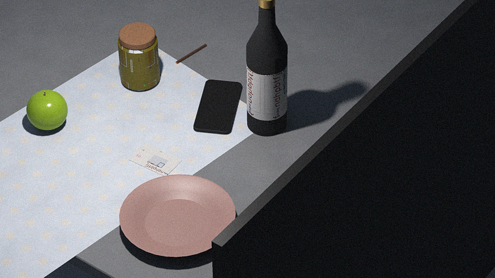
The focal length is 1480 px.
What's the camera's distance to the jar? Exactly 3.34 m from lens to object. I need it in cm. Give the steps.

Depth = 334.0 cm (given)
So the depth is 334.0 cm.
